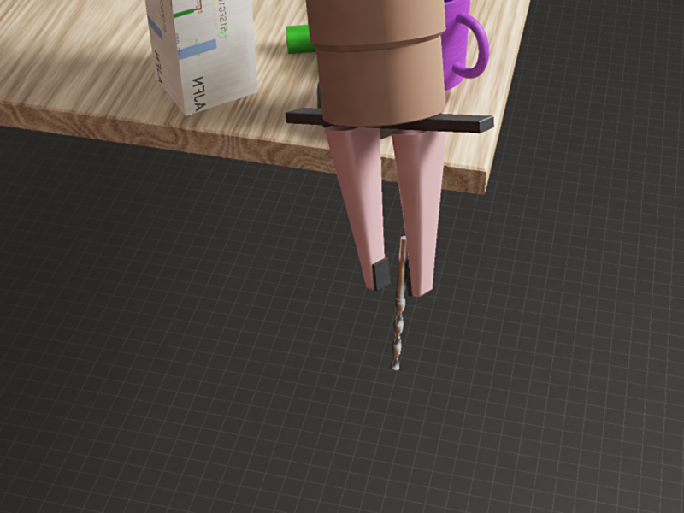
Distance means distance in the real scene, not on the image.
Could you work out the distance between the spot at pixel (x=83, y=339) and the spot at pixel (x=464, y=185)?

1051 mm

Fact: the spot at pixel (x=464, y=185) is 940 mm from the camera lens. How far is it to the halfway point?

470 mm

